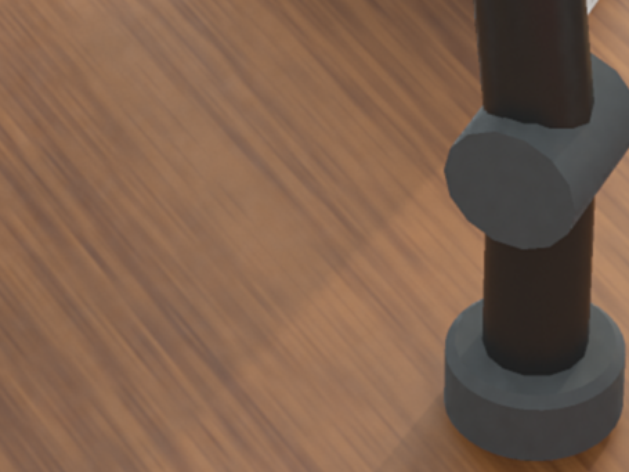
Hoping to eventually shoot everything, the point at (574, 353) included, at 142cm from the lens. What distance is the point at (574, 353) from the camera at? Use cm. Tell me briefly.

About 178cm.

